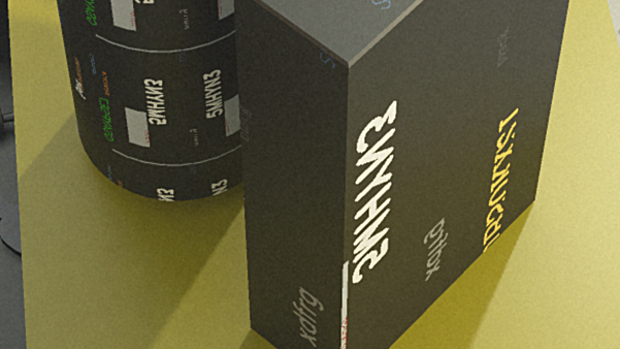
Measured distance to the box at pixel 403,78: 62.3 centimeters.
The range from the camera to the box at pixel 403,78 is 62.3 centimeters.
